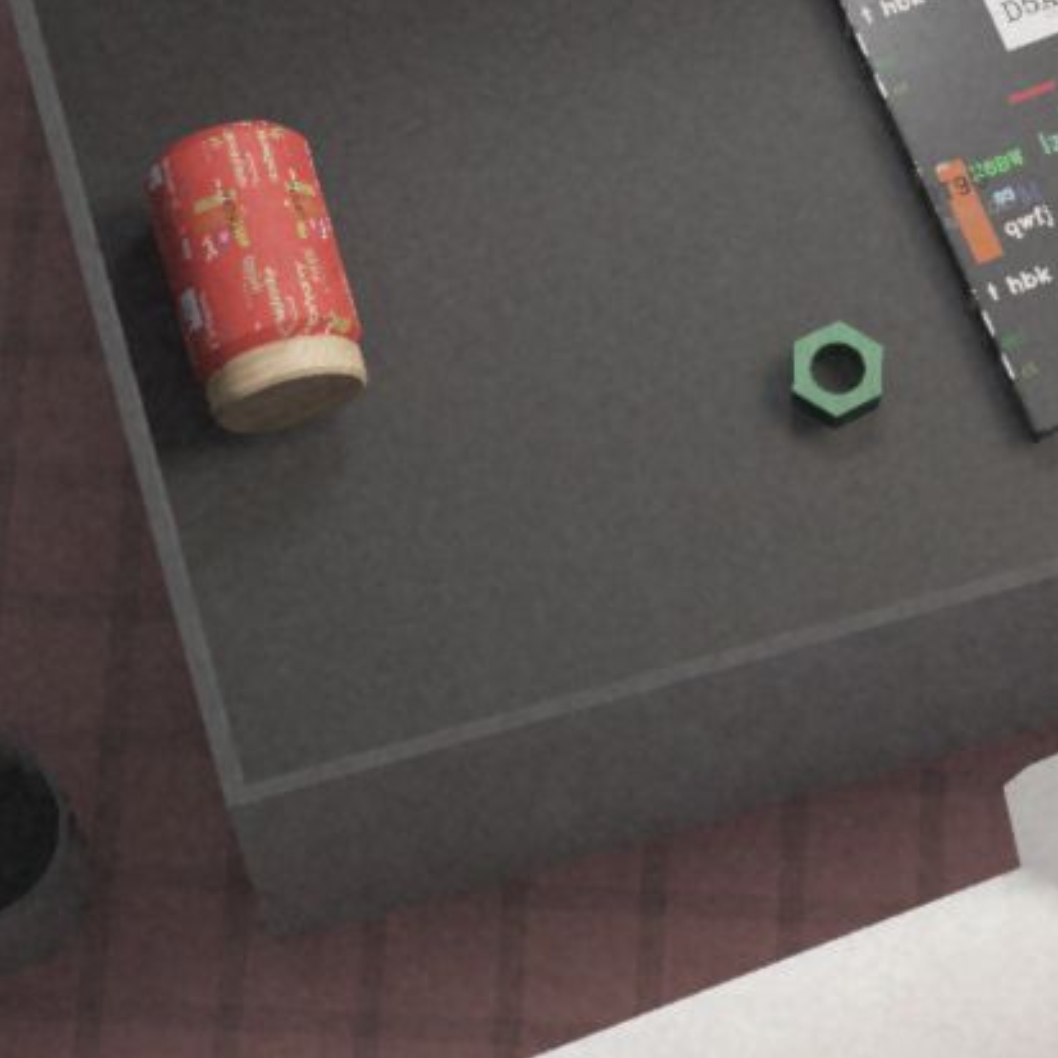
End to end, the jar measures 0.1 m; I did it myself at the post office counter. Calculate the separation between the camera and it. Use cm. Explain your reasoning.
True span = 10.0 cm (from the question)
Edge pixels: (214, 130), (297, 423)
Span in the image = sqrt((297 - 214)**2 + (423 - 130)**2) = 305 px
Focal length ~ 4270 px
Depth = focal length * true span / span in the image = 4270 * 10.0 / 305 = 140.0 cm
